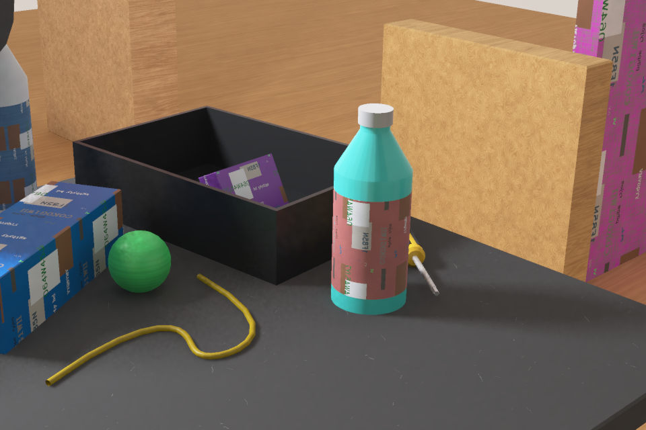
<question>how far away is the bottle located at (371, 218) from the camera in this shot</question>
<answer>About 34.6 in</answer>
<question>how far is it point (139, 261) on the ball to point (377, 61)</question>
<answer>About 156 in</answer>
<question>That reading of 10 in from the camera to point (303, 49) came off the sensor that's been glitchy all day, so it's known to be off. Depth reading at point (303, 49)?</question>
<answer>About 196.3 in</answer>
